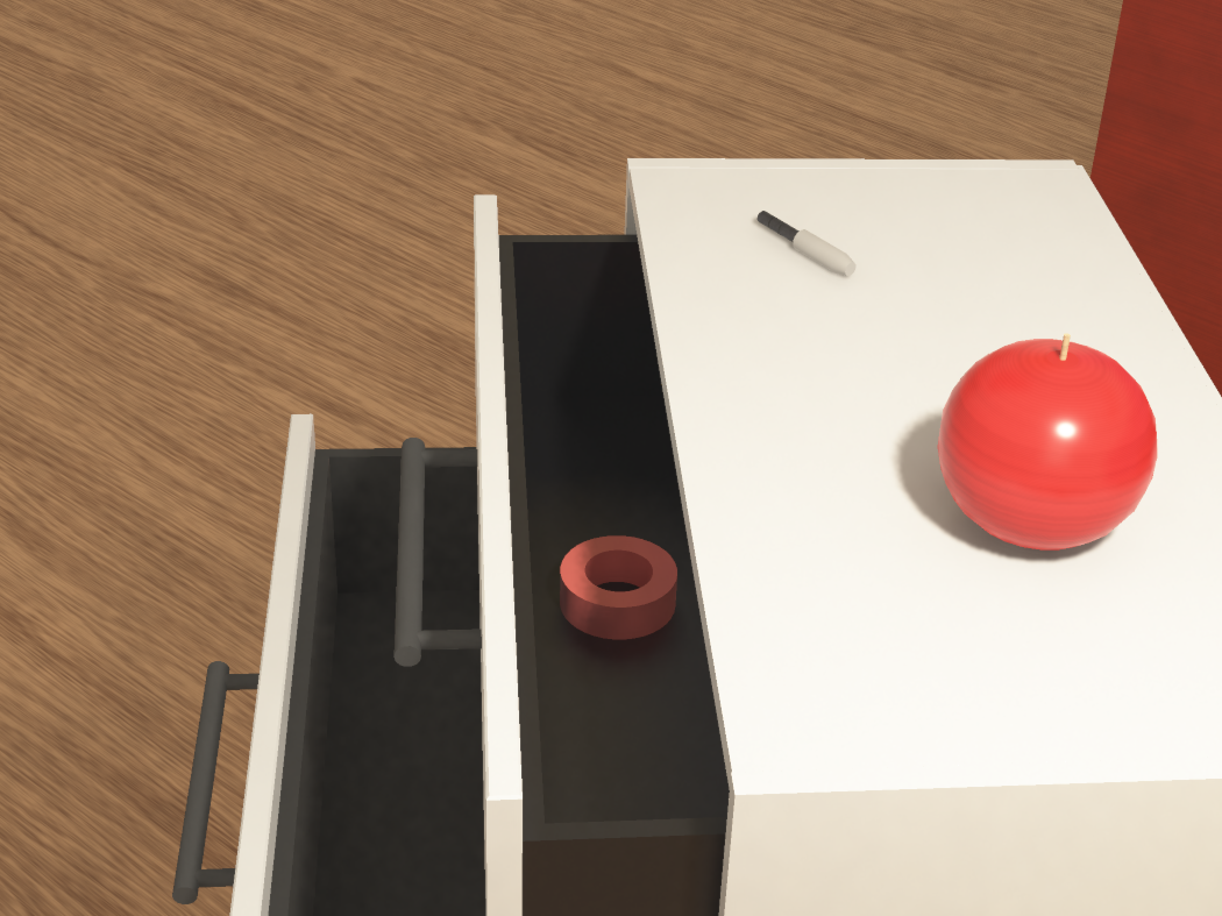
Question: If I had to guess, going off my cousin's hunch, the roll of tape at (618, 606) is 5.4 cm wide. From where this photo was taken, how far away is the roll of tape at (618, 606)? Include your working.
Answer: Actual span: about 5.3 cm
Edges: (560, 587), (675, 587)
Span in pixels = 675 - 560 = 115 px
Focal length: about 1950 px
Distance from the camera = focal length * actual span / span in pixels = 1950 * 5.3 / 115 = 89.9 cm
